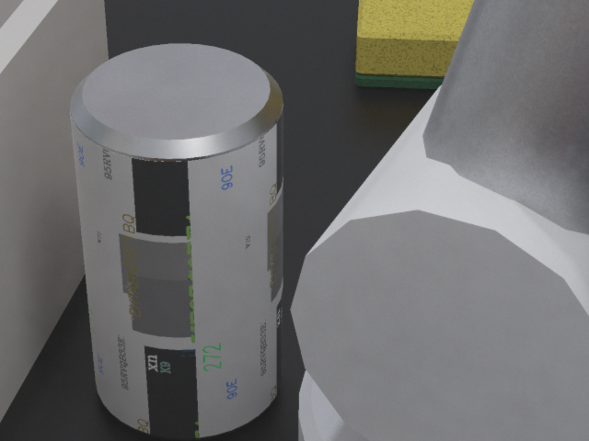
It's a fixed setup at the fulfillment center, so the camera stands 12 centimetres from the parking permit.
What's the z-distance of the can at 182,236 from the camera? 45 centimetres
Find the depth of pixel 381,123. 67.2 centimetres
